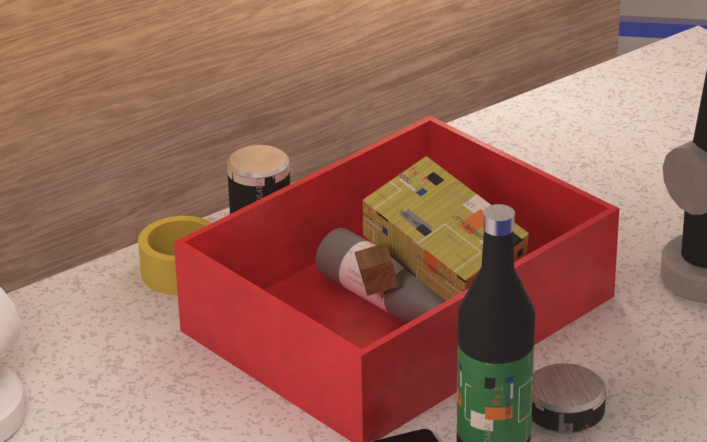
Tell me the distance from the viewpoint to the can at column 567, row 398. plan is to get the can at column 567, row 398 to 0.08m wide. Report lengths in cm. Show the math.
Real size ~ 7.6 cm
Opposite edges: (532, 397), (605, 400)
Apparent size = sqrt((605 - 532)**2 + (400 - 397)**2) = 73 px
Focal length ~ 2070 px
Distance from the camera = focal length * real size / apparent size = 2070 * 7.6 / 73 = 215.5 cm
